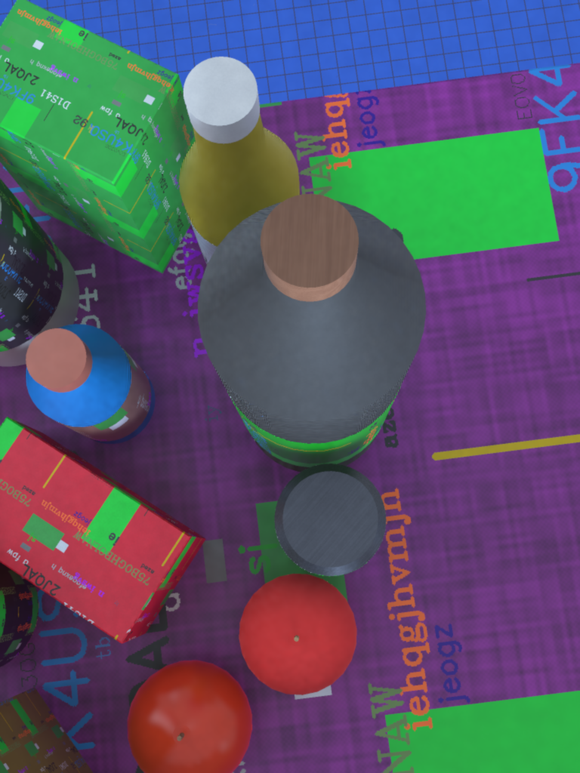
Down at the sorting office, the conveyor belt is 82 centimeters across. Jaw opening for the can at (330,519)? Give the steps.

Distance from the camera ≈ 45.7 cm
Edges: (275, 519), (385, 519)
Size in the image = 385 − 275 = 110 px
Focal length ≈ 970 px
Actual size = distance from the camera × size in the image ÷ focal length = 45.7 × 110 ÷ 970 = 5.2 cm
